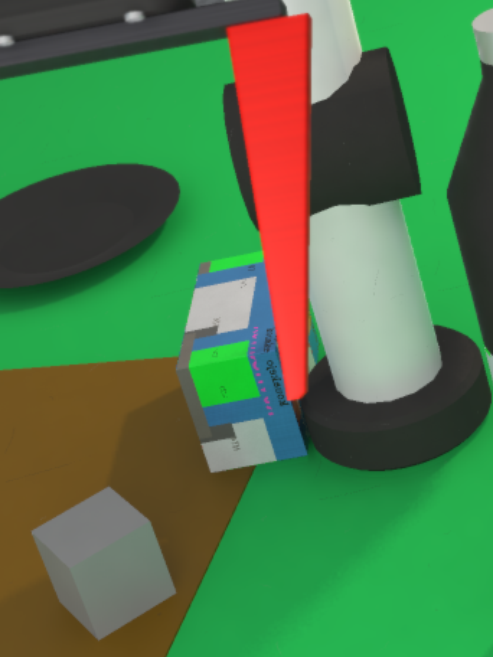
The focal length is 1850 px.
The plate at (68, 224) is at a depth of 148.7 centimeters.
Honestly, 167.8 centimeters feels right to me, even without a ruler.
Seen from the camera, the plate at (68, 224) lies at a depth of 148.7 centimeters.
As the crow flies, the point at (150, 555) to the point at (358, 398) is 15.9 centimeters.
